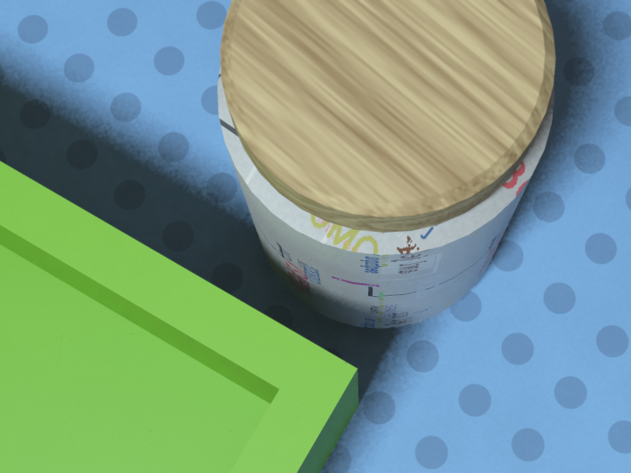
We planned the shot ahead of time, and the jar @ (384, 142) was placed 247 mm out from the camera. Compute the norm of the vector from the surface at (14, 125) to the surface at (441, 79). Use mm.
183 mm.
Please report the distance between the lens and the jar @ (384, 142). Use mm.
247 mm.
